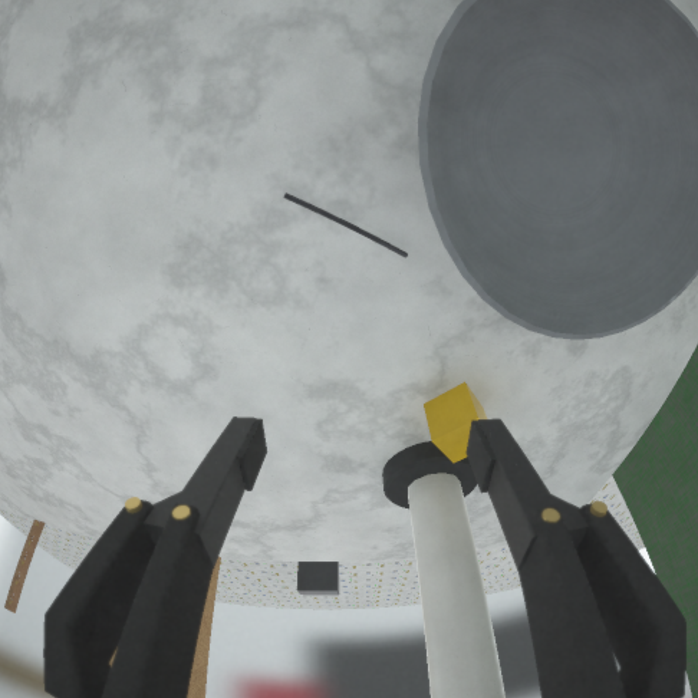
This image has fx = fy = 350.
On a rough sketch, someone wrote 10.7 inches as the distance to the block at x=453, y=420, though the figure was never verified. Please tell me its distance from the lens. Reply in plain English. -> Approximately 9 inches.
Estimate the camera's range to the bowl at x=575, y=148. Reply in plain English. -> Roughly 5.6 inches.
